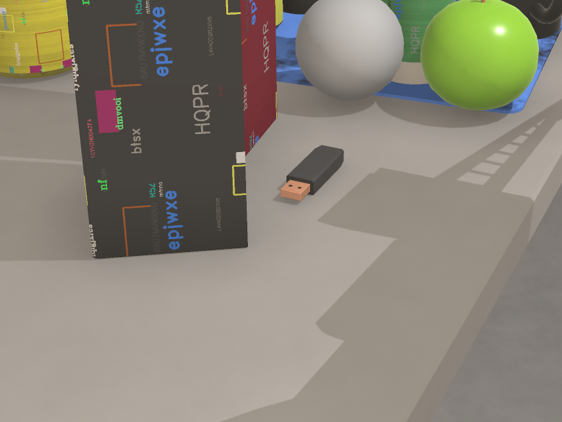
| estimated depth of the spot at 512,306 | 185.1 cm |
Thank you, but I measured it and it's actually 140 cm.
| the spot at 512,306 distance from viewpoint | 140 cm |
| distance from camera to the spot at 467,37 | 51.4 cm |
